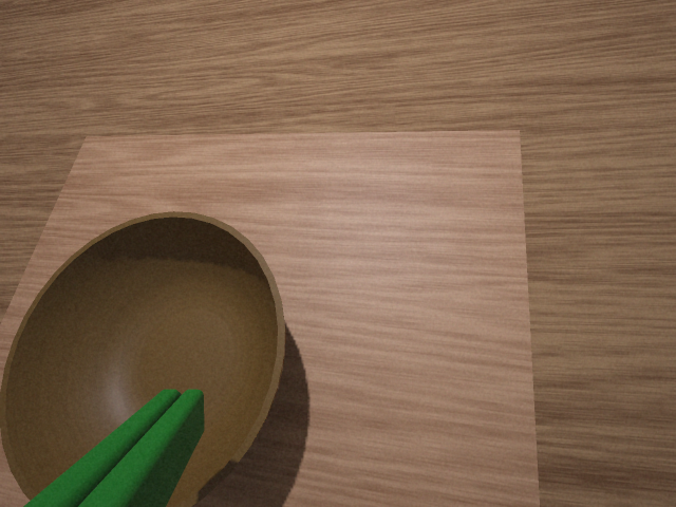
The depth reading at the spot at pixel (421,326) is 17.7 cm.
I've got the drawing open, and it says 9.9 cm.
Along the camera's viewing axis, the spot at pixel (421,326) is 9.9 cm out.
